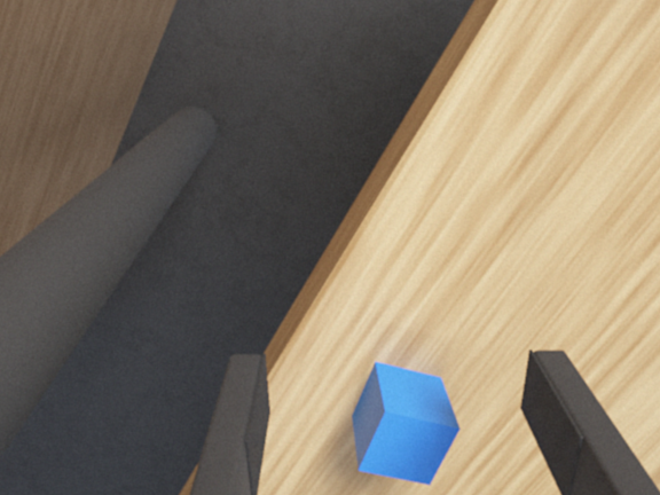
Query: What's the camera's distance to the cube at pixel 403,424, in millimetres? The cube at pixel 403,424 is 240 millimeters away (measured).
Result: 240
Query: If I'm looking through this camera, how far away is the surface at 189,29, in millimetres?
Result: 1176
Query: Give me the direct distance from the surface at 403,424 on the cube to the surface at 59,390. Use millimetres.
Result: 1607
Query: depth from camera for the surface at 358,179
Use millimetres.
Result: 1339
